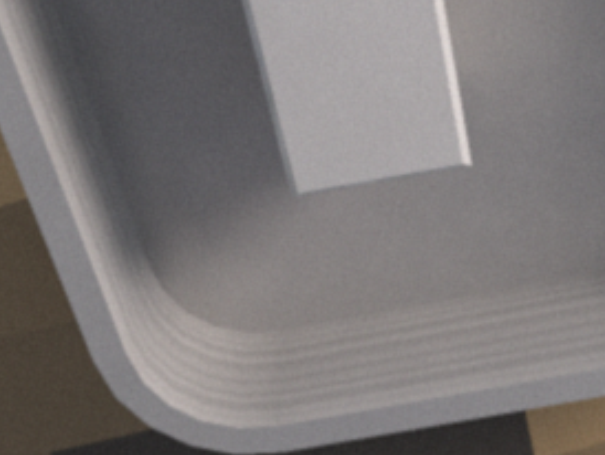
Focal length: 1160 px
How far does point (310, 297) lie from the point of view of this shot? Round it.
About 9 inches from the camera.

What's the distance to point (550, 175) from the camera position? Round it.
It's about 9 inches away.

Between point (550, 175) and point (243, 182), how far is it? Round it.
I get 2 inches.

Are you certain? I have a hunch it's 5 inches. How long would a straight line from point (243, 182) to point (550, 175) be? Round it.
Somewhere around 2 inches.

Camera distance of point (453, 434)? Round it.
Its depth is about 10 inches.

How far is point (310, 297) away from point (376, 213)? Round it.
About 1 inch, straight-line.

